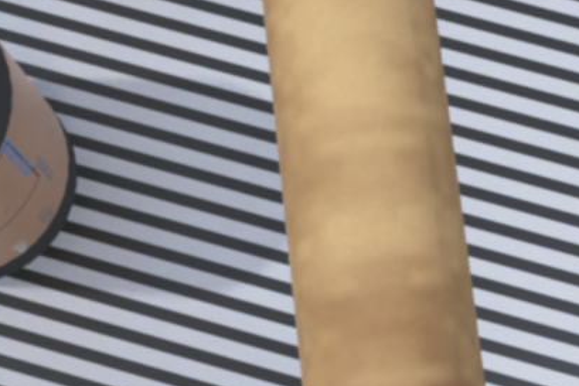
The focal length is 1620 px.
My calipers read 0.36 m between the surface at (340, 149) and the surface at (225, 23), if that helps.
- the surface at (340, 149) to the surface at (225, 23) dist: 0.36 m
